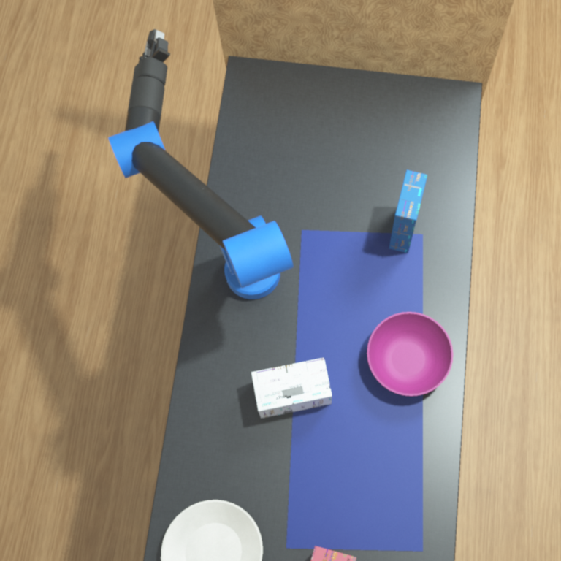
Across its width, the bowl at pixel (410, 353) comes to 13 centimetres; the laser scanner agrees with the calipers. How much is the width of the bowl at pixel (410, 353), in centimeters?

13 centimetres

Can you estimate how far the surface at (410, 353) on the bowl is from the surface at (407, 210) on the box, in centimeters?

23 centimetres

